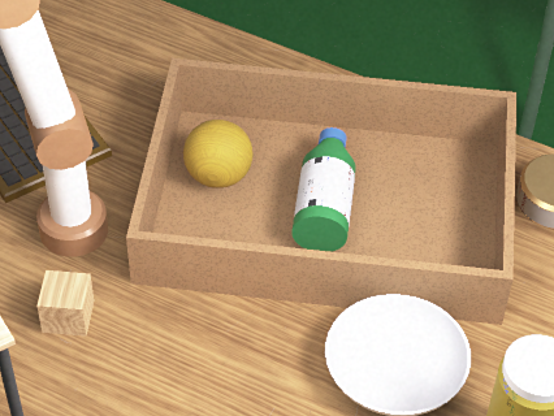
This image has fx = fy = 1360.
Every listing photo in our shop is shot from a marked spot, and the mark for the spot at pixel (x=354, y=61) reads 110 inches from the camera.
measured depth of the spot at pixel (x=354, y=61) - 110 inches
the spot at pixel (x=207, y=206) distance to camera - 54.9 inches
